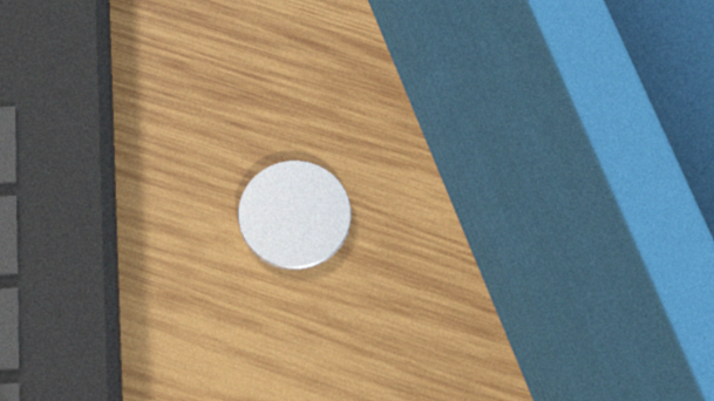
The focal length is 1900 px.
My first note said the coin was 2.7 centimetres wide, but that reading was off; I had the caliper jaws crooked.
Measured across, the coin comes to 2.3 centimetres.
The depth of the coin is 38.7 centimetres.
